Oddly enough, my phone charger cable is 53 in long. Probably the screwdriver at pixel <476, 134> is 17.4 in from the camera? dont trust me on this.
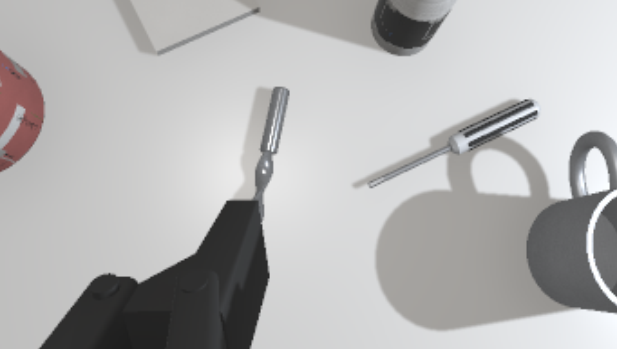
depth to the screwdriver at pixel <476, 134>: 15.9 in
